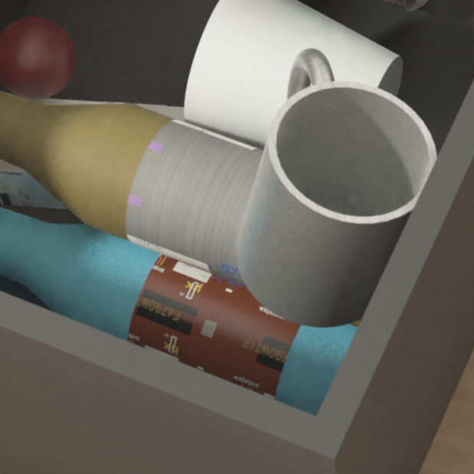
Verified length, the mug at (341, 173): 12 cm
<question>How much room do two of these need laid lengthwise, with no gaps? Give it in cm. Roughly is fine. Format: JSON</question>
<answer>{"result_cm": 24}</answer>
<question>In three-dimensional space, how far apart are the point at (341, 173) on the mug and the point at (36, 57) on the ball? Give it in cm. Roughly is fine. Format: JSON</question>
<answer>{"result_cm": 22}</answer>
